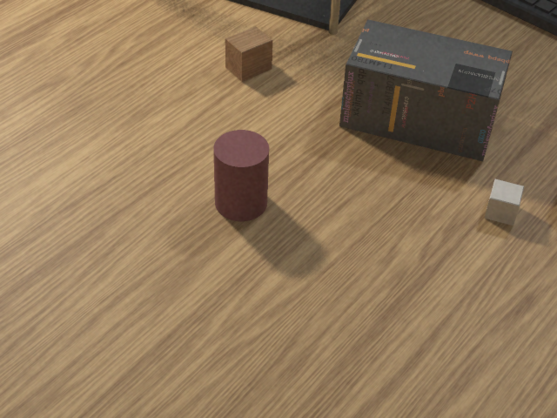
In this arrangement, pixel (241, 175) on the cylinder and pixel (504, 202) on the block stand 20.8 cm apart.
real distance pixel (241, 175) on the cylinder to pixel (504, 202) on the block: 20.8 cm
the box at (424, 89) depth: 76.1 cm
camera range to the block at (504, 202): 72.7 cm
